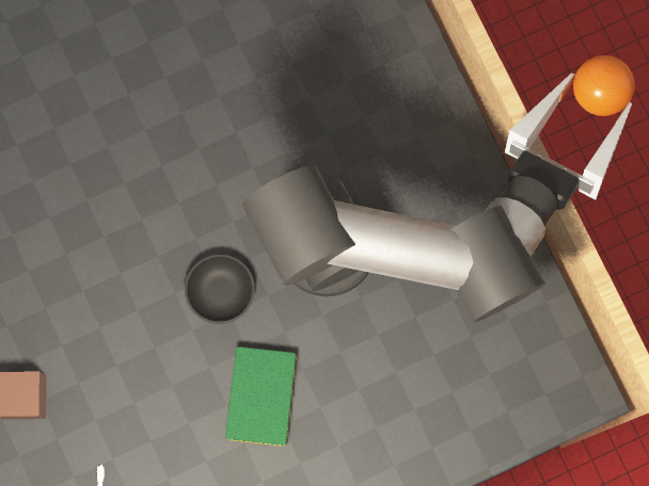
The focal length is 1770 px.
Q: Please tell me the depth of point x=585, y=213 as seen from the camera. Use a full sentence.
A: The distance between the lens and point x=585, y=213 is 9.8 ft.
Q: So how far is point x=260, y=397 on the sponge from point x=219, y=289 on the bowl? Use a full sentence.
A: A straight line from point x=260, y=397 on the sponge to point x=219, y=289 on the bowl would be 0.5 ft long.
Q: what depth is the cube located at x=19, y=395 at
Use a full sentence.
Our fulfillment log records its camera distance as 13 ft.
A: Measured from the camera, the cube located at x=19, y=395 is 13 ft away.
